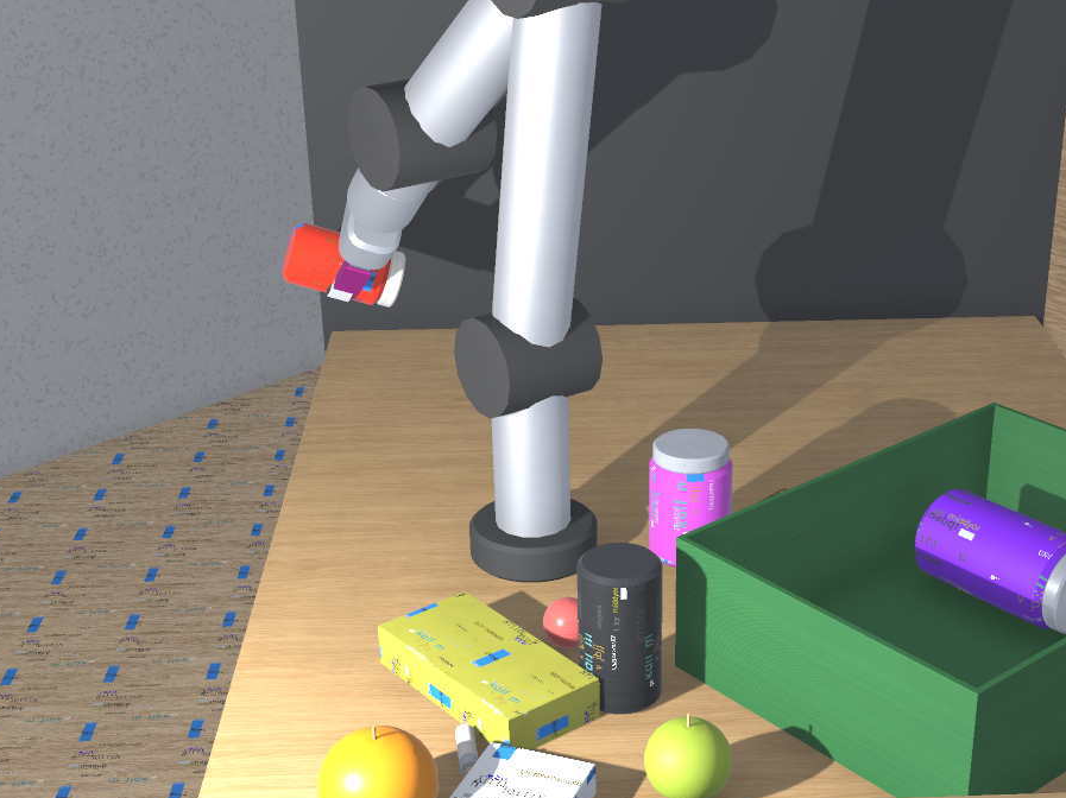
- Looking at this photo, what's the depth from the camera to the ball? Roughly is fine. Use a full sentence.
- The scene depth at the ball is 142 cm.
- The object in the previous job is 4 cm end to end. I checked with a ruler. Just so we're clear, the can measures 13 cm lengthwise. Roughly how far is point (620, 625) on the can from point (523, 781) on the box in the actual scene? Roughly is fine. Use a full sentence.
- In the real scene, point (620, 625) on the can and point (523, 781) on the box are separated by 15 cm, point to point.
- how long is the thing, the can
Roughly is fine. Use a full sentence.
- The longest visible dimension of the can is 13 cm.
